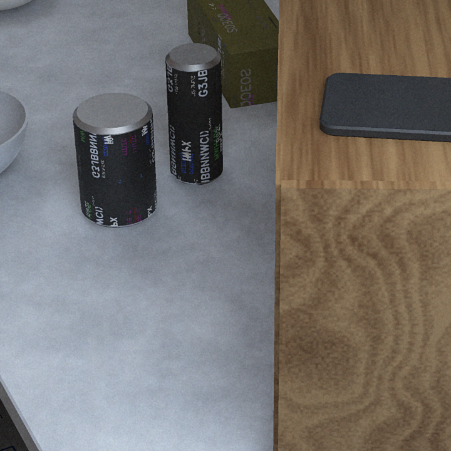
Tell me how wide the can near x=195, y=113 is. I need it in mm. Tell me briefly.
I'd say 52 mm.
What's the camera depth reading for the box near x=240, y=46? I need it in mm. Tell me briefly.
I'd estimate 1411 mm.
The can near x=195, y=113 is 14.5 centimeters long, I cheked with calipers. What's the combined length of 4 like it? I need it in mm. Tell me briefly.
That would be 580 mm.
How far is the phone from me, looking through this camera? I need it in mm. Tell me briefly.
Depth: 924 mm.
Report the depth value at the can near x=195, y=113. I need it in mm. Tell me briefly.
The depth is 1312 mm.
